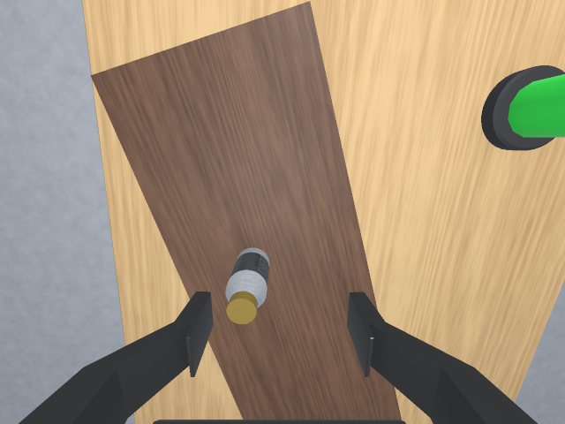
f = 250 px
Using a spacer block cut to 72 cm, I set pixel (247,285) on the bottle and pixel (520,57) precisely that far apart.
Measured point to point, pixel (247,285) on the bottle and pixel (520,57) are 72 cm apart.
